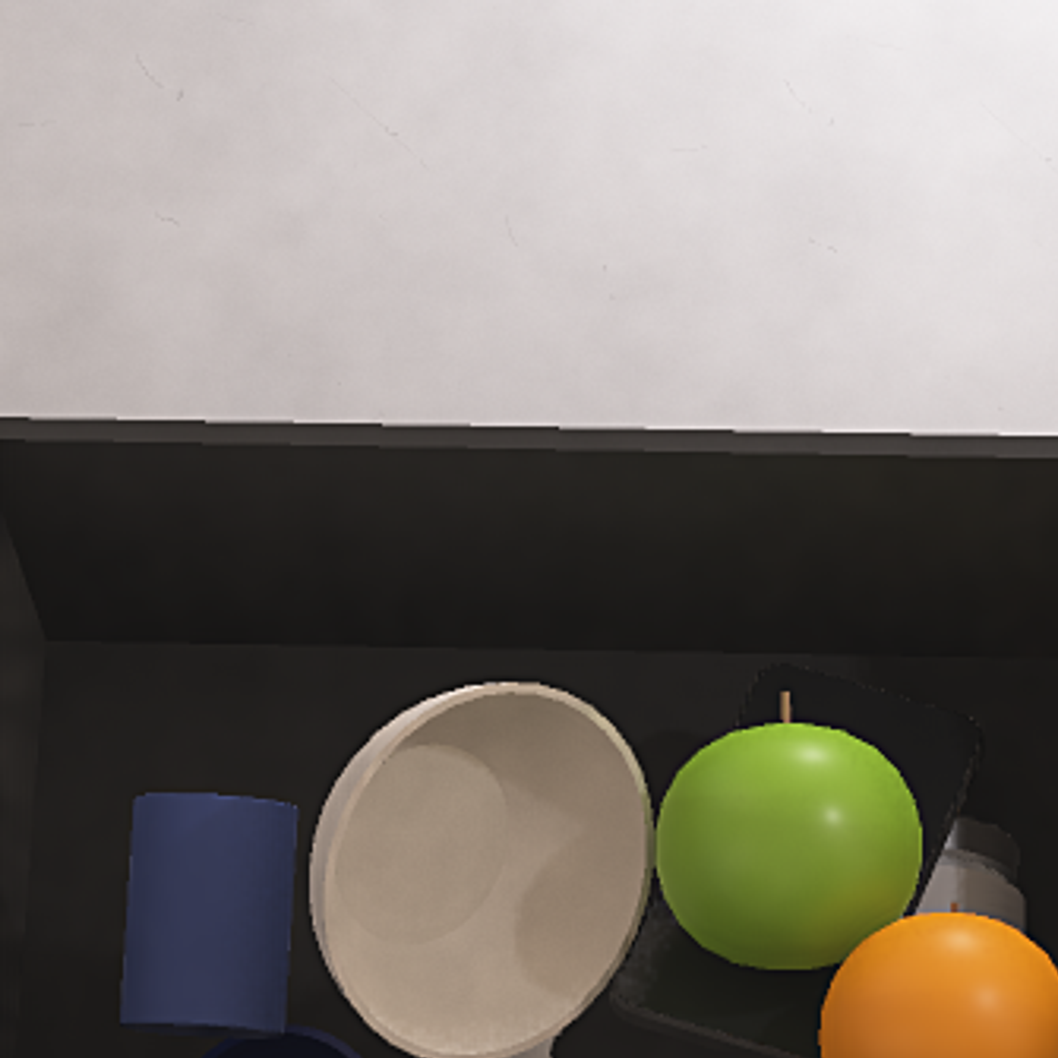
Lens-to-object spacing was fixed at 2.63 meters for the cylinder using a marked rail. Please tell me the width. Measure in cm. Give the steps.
Distance = 263.0 cm (given)
Edges: (126, 910), (287, 921)
Apparent span = √((287 − 126)² + (921 − 910)²) = 161 px
Focal length ≈ 8560 px
Physical span = distance × apparent span ÷ focal length = 263.0 × 161 ÷ 8560 = 4.9 cm
